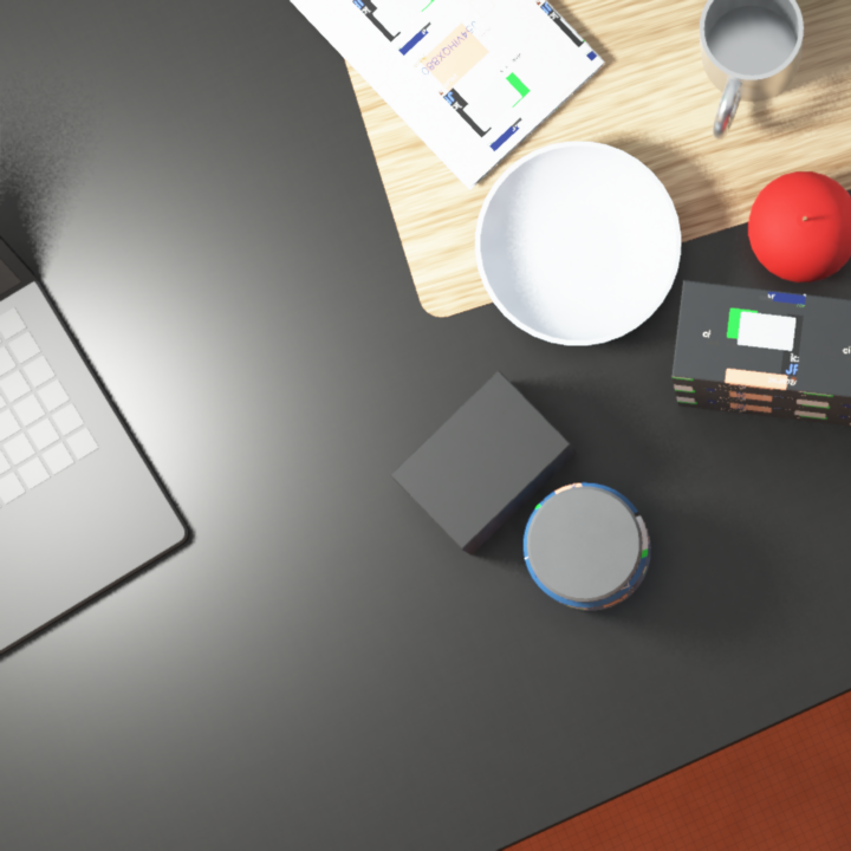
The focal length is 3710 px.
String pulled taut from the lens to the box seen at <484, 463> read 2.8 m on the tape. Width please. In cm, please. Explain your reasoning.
Distance = 280.0 cm (your figure)
Edges: (429, 516), (538, 410)
Apparent span = √((538 - 429)² + (516 - 410)²) = 152 px
Physical span = distance · apparent span / focal length = 280.0 · 152 / 3710 = 11.5 cm
